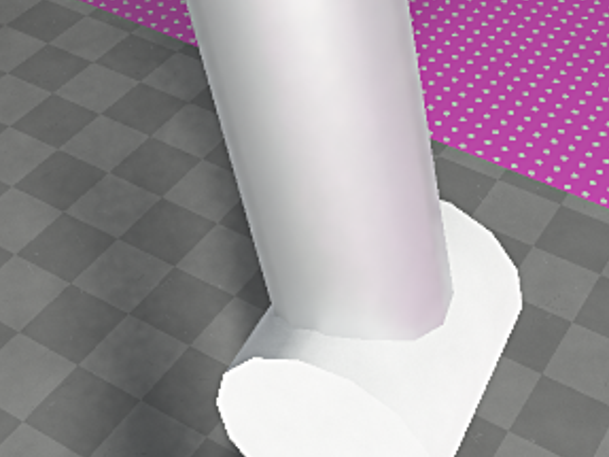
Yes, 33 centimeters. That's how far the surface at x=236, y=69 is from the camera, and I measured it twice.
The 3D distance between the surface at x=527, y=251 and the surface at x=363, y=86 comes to 44 centimeters.
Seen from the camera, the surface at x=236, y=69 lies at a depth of 33 centimeters.
